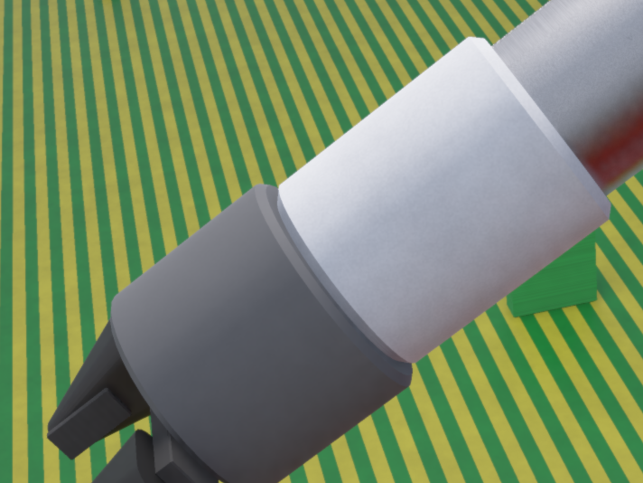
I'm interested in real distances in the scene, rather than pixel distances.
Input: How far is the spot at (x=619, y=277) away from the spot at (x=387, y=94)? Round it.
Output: 30 in
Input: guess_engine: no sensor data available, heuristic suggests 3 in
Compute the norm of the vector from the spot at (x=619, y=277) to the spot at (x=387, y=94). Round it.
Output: 30 in
